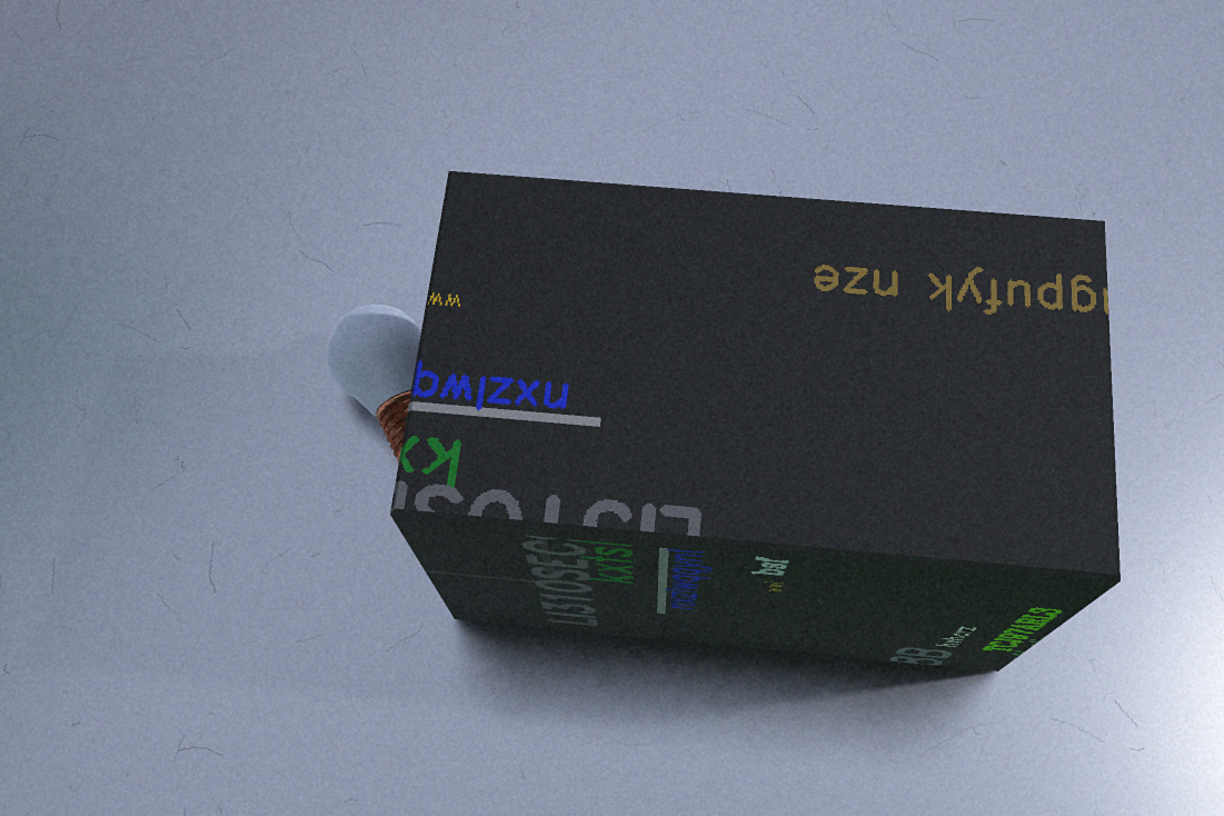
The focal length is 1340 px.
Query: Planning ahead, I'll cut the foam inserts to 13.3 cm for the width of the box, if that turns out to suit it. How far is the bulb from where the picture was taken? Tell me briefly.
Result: 28.2 cm from the camera.
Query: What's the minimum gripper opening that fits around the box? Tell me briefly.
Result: About 11.2 cm.
